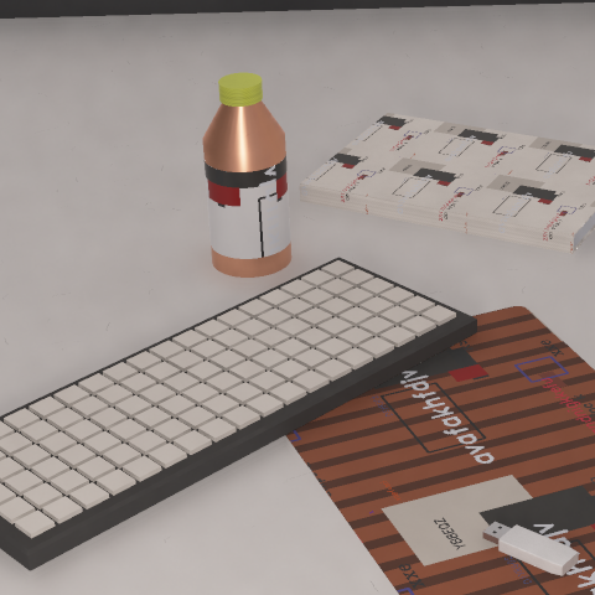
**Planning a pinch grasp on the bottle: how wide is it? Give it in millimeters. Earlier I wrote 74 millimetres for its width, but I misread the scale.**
56 millimetres

